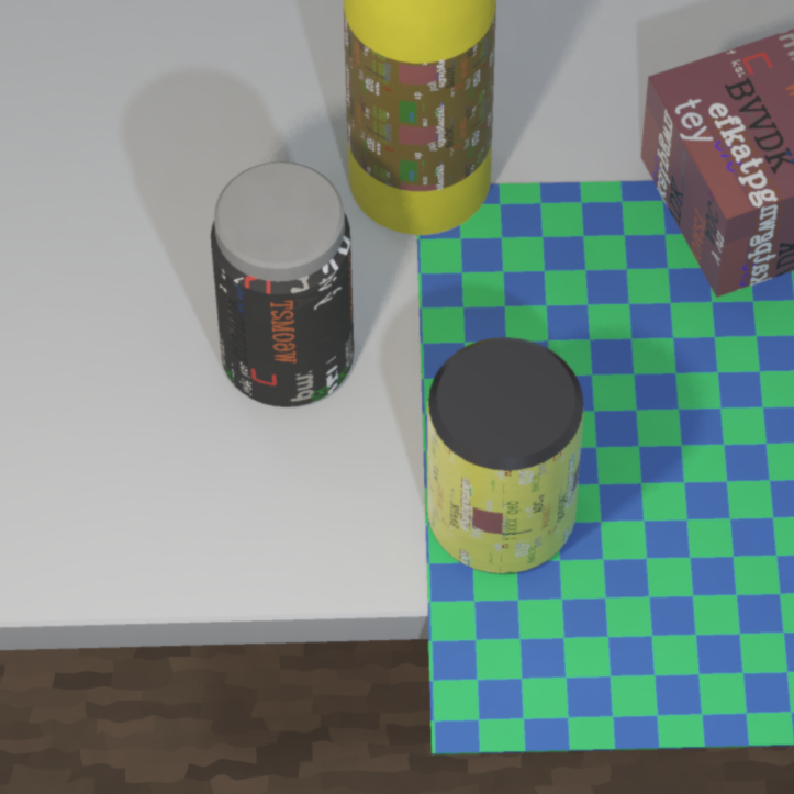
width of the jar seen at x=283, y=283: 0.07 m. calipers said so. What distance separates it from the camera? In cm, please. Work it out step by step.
True size ≈ 7.0 cm (from the question)
Endpoints: (215, 286), (351, 282)
Size in pixels = √((351 - 215)² + (286 - 282)²) = 136 px
Focal length ≈ 3440 px
Distance = focal length · true size / size in pixels = 3440 · 7.0 / 136 = 177.1 cm
